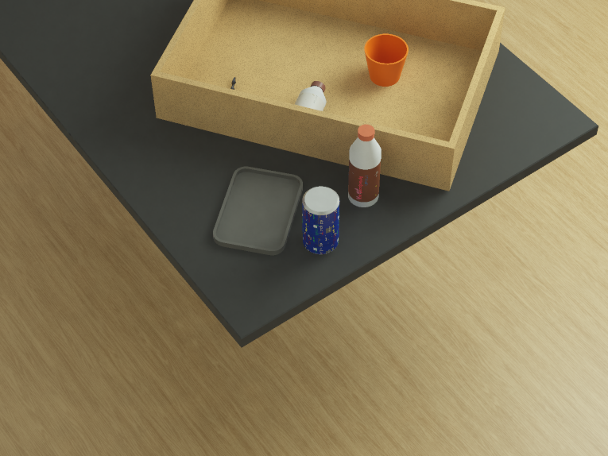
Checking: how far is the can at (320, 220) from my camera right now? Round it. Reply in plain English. It's roughly 2.3 meters from the lens.
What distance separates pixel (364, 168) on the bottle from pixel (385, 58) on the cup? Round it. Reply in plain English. About 0.4 meters, straight-line.
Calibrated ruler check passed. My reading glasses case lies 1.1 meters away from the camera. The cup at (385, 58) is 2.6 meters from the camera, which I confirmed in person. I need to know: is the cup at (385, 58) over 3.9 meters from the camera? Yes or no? no
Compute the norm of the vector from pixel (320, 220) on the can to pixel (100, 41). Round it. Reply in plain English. I get 0.7 meters.
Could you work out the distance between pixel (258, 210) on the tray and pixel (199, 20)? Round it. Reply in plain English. Straight line: 0.4 meters.
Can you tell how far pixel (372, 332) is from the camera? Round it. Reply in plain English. Depth: 2.9 meters.
